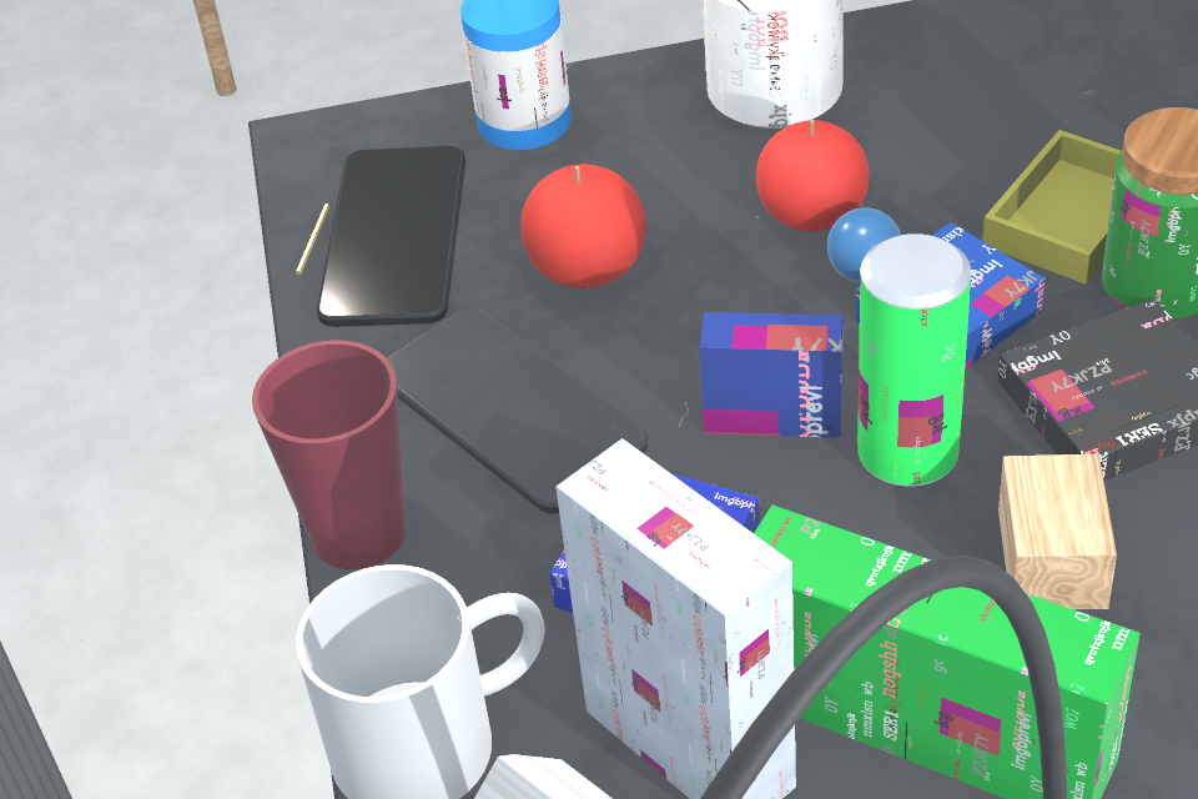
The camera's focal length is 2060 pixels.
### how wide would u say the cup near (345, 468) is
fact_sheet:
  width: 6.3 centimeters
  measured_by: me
6.3 centimeters

